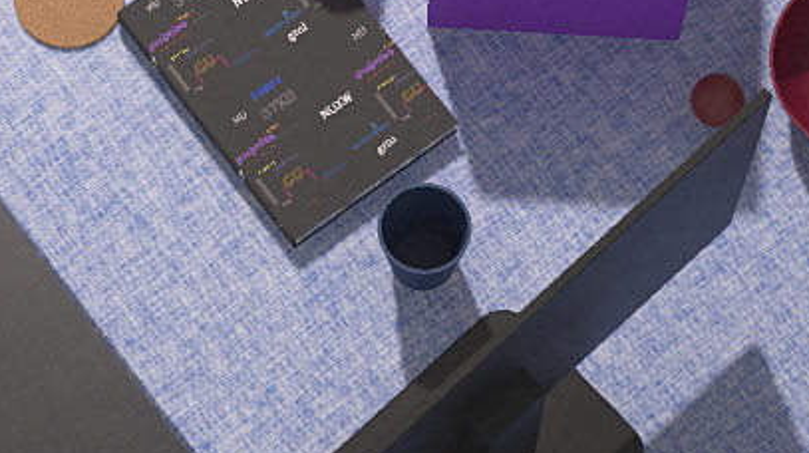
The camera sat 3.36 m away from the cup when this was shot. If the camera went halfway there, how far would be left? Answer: 1.68 m
